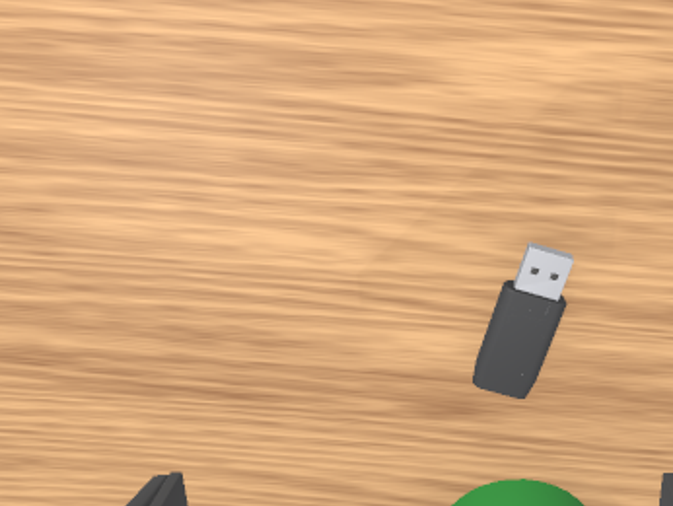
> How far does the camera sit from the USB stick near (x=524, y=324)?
20 cm or so.
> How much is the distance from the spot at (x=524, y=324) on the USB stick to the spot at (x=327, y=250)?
About 5.5 cm.
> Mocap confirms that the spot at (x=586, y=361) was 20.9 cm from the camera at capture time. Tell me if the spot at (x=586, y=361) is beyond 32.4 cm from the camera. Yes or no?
No.
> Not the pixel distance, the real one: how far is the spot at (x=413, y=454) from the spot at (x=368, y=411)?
2 cm
